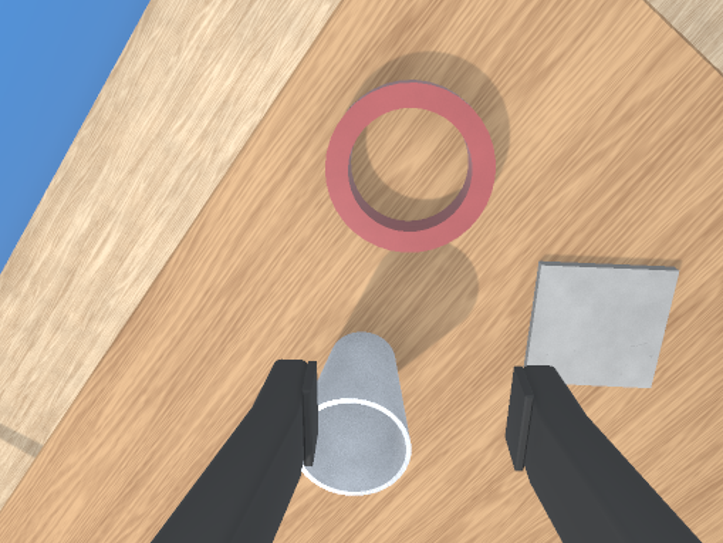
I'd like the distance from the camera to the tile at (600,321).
Roughly 16.1 inches from the viewpoint.

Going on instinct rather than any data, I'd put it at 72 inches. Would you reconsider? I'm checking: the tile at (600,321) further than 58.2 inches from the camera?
no

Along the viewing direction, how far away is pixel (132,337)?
Maybe 17.6 inches.

